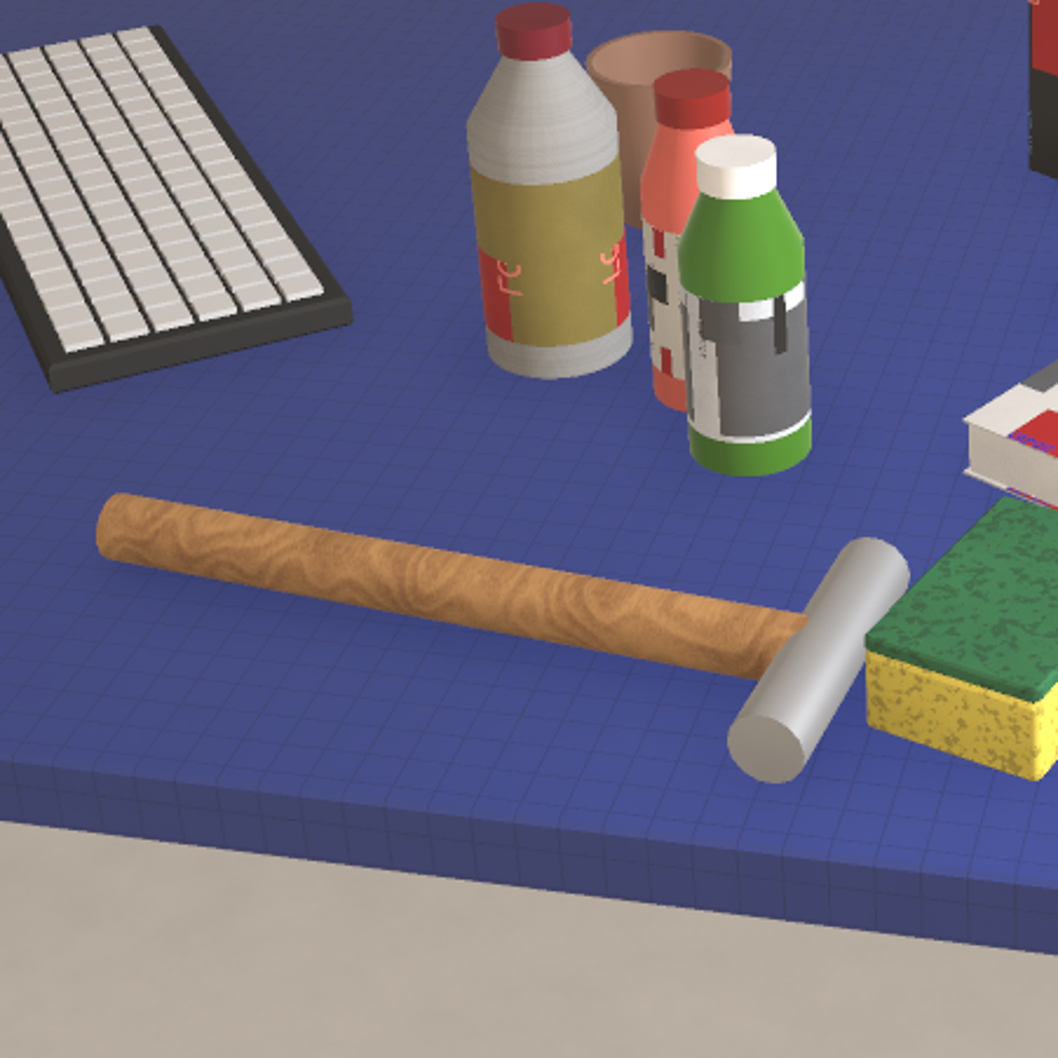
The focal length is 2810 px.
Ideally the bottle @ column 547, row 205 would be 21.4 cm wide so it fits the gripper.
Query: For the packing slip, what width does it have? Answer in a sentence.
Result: It's about 6 cm across.
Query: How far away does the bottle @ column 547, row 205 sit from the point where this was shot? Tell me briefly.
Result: About 112.9 cm.
